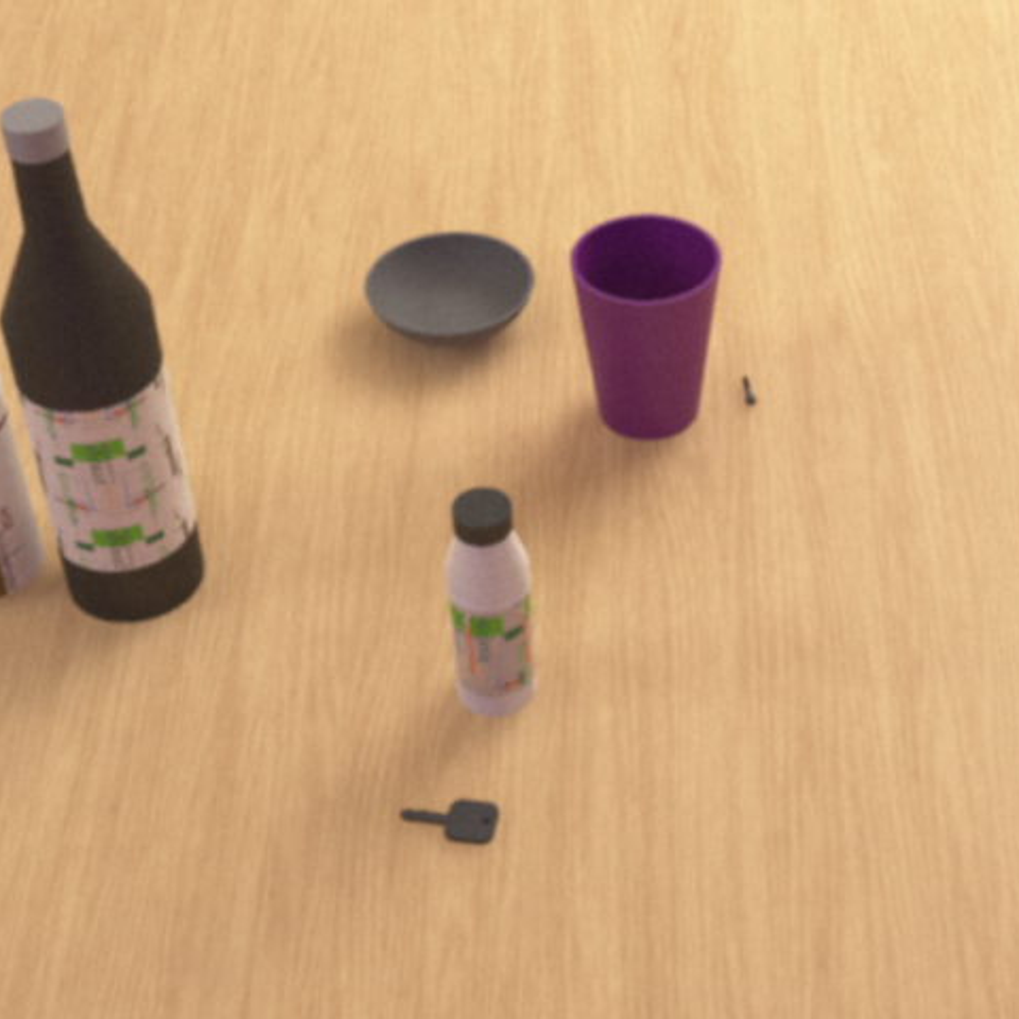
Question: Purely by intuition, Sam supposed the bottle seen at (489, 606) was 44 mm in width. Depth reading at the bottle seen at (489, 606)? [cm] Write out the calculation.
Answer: True size ≈ 4.0 cm
Endpoints: (450, 604), (530, 597)
Apparent size = √((530 − 450)² + (604 − 597)²) = 80 px
Focal length ≈ 2320 px
Depth = focal length × true size ÷ apparent size = 2320 × 4.0 ÷ 80 = 116.0 cm
